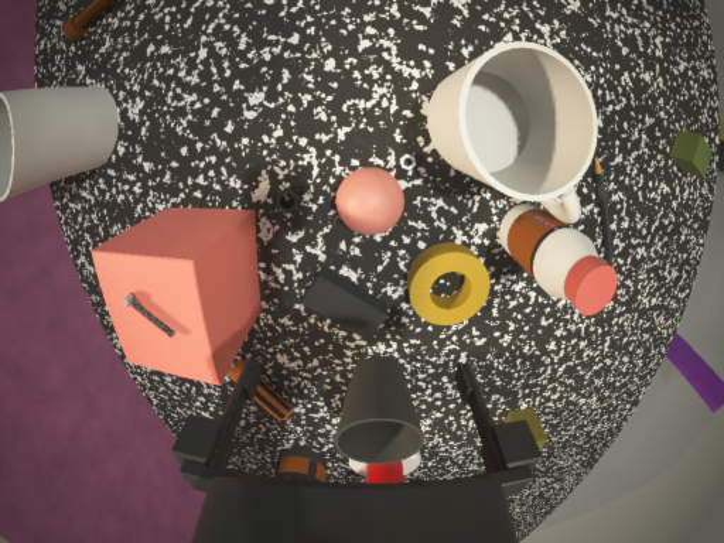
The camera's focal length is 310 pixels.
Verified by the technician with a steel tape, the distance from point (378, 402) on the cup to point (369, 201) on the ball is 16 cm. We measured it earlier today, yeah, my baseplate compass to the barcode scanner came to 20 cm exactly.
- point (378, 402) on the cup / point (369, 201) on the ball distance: 16 cm
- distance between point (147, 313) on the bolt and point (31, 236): 53 cm
